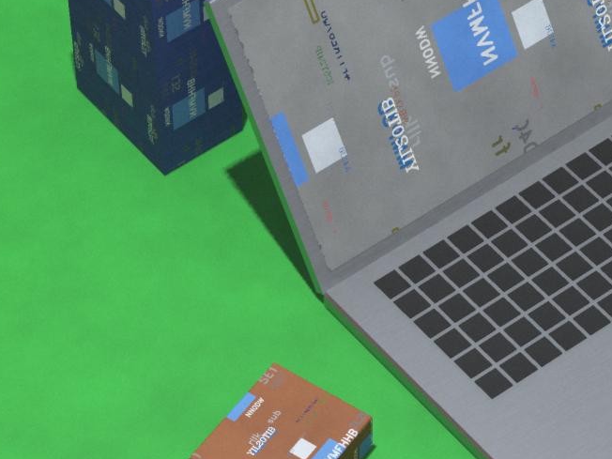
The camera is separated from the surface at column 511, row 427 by 6 feet.
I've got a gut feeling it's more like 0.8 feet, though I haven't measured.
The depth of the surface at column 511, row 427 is 6 feet.
